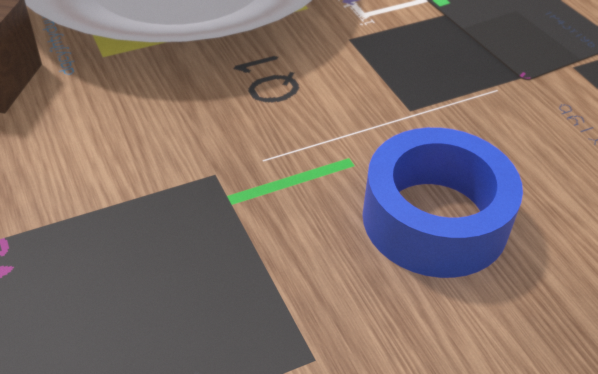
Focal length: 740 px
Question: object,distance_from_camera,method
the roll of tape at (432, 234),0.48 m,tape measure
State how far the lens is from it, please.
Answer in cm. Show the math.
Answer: Distance from the camera ≈ 48.0 cm (from the question)
Answer: 48.0 cm
